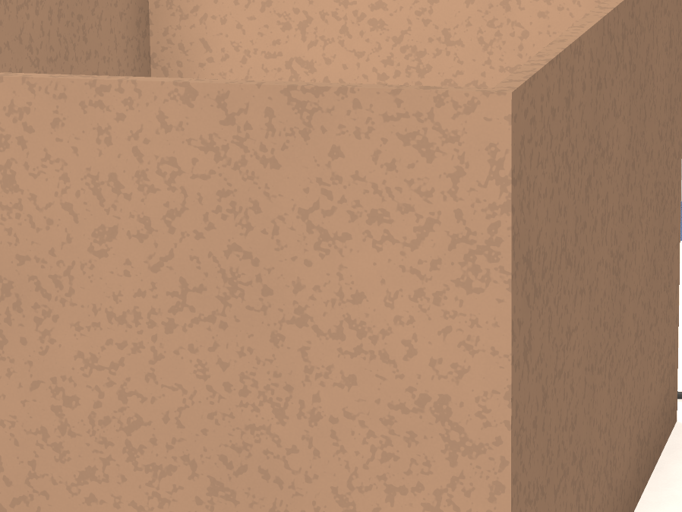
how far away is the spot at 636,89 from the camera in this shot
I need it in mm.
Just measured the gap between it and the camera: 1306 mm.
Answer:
1306
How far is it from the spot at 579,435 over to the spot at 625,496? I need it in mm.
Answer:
170
